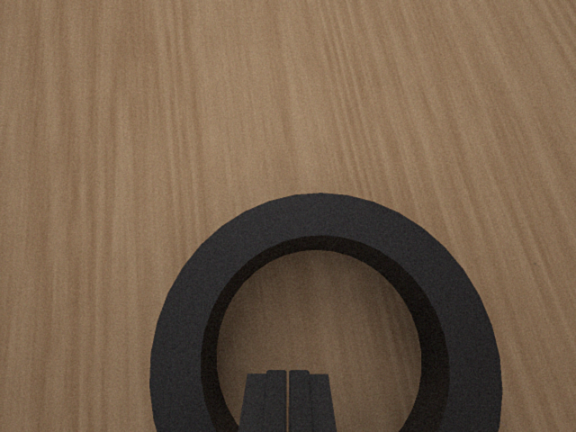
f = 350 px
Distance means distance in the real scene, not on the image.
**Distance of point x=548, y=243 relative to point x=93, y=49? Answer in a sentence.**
They're about 22.6 centimetres apart.

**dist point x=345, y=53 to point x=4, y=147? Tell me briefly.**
~16.4 centimetres

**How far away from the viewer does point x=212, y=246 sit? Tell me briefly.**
Around 11.7 centimetres.

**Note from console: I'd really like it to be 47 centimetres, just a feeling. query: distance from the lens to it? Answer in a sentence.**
I'd estimate 11.7 centimetres.

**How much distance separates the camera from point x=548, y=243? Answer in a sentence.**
It's about 14.1 centimetres away.

